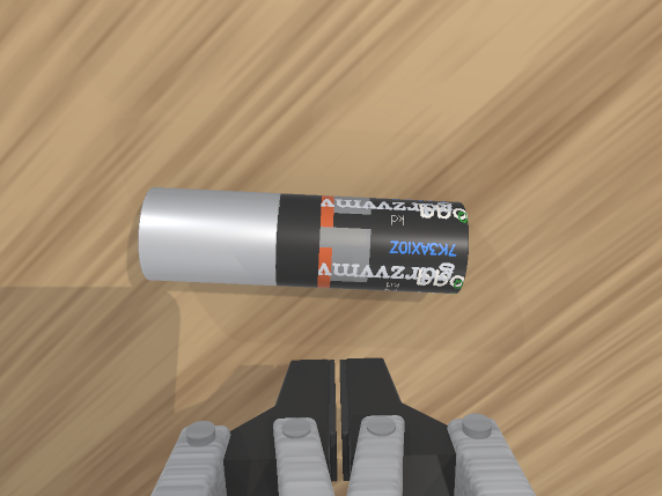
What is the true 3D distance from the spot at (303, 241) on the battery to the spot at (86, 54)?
2.5 inches
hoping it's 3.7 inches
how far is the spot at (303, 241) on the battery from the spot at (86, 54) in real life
2.5 inches
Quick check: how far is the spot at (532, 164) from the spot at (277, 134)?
2.4 inches
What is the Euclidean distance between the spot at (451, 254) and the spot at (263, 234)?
1.6 inches
